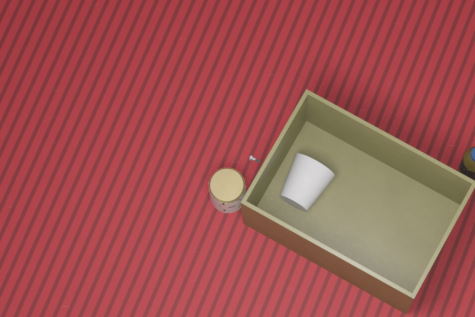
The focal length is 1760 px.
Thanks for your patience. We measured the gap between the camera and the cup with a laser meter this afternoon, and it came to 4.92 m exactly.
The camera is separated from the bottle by 4.89 m.
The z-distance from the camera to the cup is 4.92 m.
